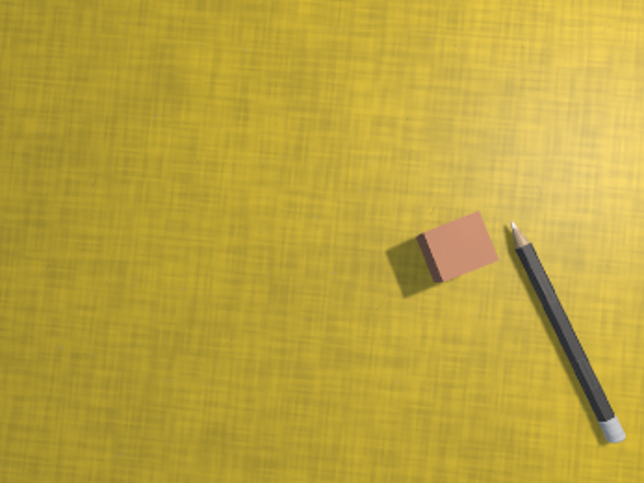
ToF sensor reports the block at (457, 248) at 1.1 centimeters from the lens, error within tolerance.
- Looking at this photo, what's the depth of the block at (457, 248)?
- About 30.4 centimeters, going by the photo. Is 1.1 centimeters a typo?
